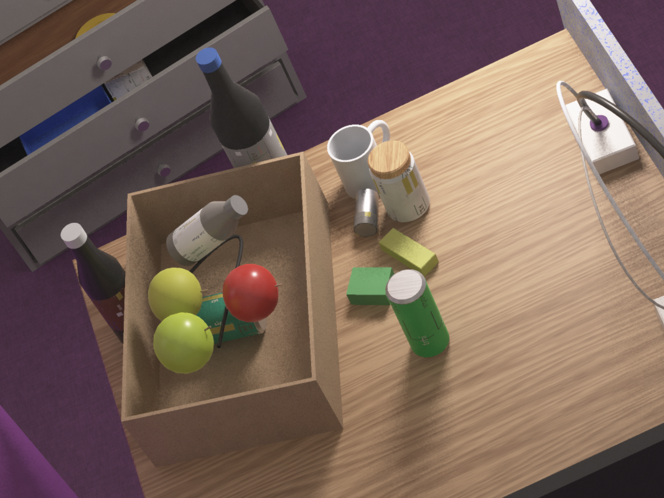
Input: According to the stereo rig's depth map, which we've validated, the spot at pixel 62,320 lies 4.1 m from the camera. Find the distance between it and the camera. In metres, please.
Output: 4.1 m.
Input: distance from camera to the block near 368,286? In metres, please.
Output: Approximately 2.7 m.
